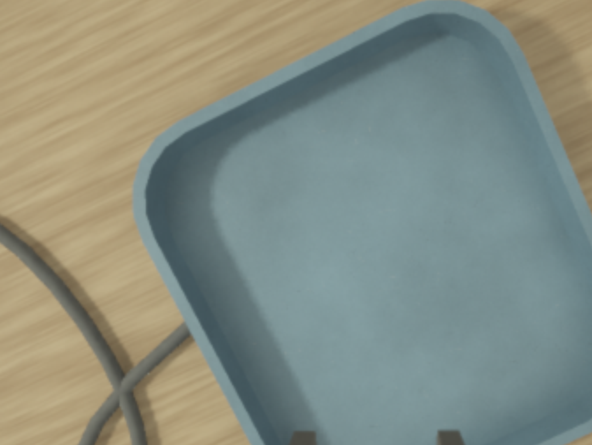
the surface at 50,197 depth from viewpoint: 24 cm.
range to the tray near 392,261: 22 cm.
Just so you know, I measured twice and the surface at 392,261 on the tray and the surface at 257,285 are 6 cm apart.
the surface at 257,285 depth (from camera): 21 cm.
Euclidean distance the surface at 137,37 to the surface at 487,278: 18 cm.
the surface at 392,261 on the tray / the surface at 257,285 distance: 6 cm.
